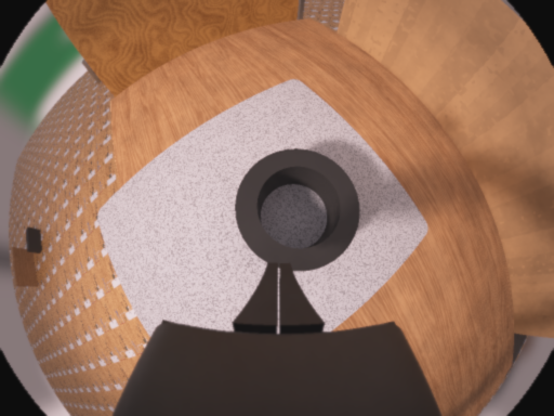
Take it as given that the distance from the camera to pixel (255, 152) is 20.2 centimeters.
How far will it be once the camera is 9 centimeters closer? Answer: 11.2 centimeters
